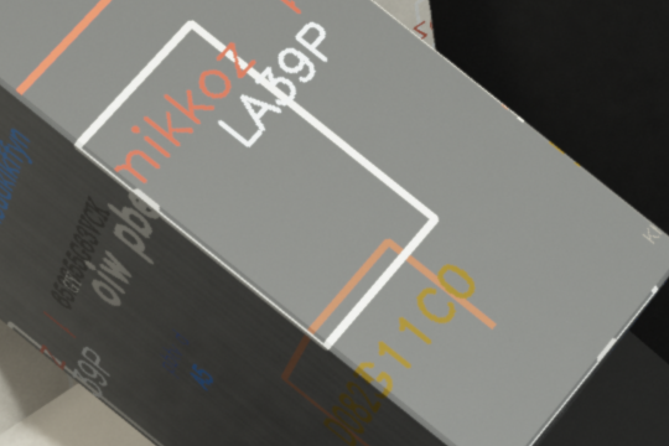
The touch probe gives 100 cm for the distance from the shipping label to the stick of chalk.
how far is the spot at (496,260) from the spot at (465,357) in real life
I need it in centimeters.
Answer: 2.1 centimeters
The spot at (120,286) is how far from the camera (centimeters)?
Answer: 76.5 centimeters
